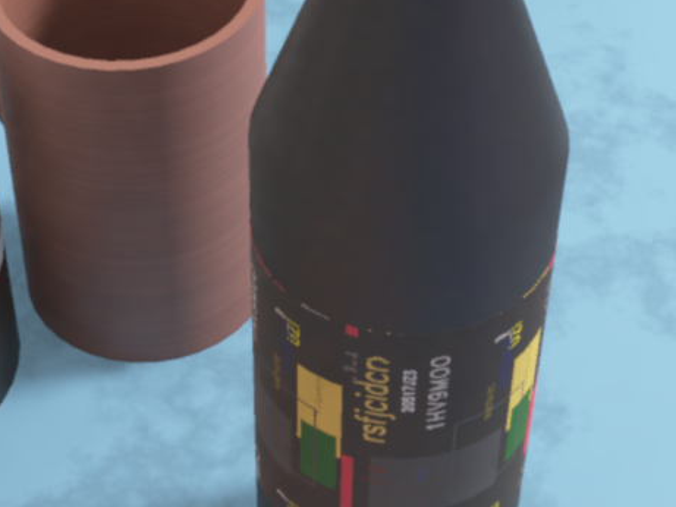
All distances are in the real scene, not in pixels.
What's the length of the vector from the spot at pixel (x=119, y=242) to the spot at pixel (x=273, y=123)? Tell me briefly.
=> Straight line: 12.9 centimetres.
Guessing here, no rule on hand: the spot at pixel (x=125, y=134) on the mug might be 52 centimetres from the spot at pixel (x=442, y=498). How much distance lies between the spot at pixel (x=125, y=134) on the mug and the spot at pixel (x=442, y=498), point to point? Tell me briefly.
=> My estimate is 11.4 centimetres.
